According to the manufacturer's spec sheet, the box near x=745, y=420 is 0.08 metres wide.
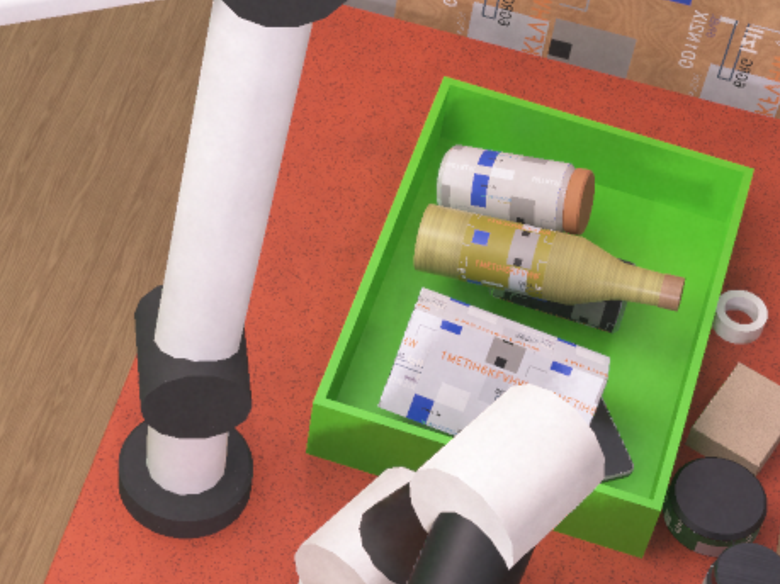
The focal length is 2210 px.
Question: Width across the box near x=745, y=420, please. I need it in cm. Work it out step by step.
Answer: True size ≈ 8.0 cm (your figure)
No estimate is needed, so the answer is 8.0 cm.
